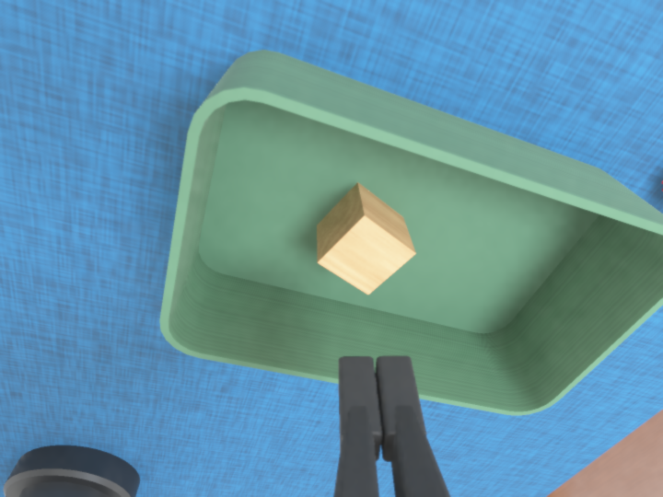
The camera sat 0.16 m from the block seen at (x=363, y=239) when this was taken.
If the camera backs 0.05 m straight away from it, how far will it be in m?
0.21 m
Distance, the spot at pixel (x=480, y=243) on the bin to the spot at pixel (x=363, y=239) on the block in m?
Roughly 0.071 m
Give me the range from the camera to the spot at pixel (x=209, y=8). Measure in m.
Roughly 0.14 m
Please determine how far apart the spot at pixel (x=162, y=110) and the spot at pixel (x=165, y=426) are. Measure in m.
Roughly 0.221 m
